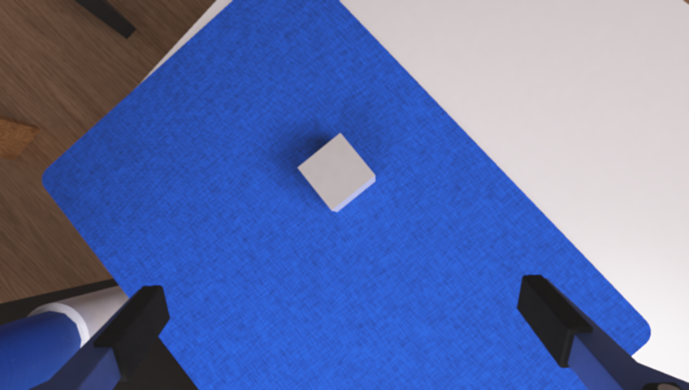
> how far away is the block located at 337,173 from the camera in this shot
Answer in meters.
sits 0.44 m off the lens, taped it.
0.44 m
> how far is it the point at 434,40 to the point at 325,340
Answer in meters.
0.456 m
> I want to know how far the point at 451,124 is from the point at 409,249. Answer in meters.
0.185 m
